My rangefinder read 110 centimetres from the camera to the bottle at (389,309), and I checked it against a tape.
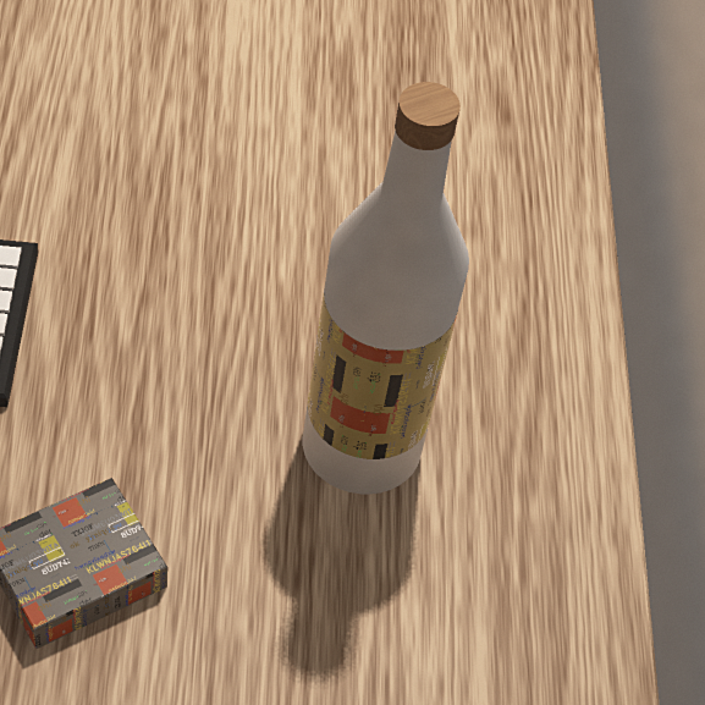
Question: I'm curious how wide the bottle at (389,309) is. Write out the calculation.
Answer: Distance from the camera = 110.0 cm (given)
Edge pixels: (326, 276), (459, 298)
Apparent size = √((459 - 326)² + (298 - 276)²) = 135 px
Focal length ≈ 1700 px
Actual size = distance from the camera × apparent size / focal length = 110.0 × 135 / 1700 = 8.7 cm
